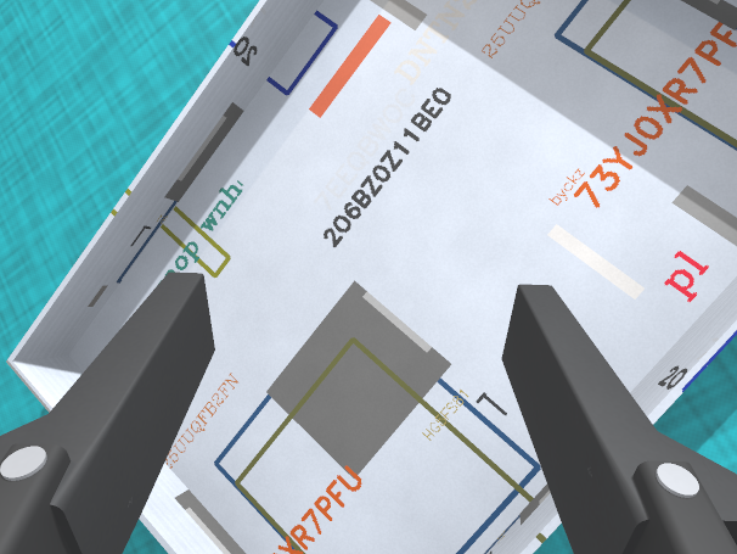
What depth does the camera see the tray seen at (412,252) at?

It's about 17.1 centimeters away.

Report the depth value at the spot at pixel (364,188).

Its depth is about 17.7 centimeters.

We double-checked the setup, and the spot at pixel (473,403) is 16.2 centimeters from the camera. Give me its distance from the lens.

That's 16.2 centimeters.

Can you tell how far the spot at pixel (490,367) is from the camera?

16.1 centimeters from the camera.

